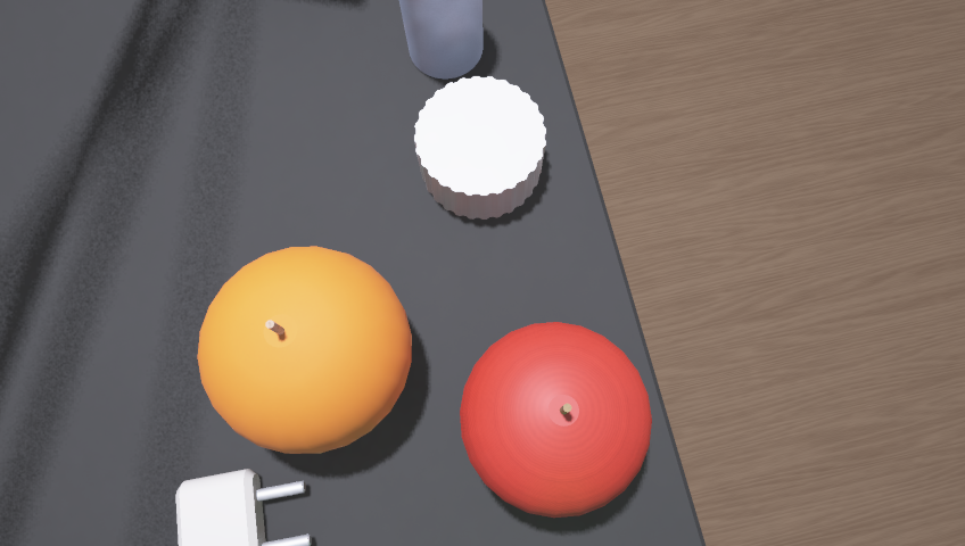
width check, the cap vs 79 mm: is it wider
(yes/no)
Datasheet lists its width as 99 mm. yes
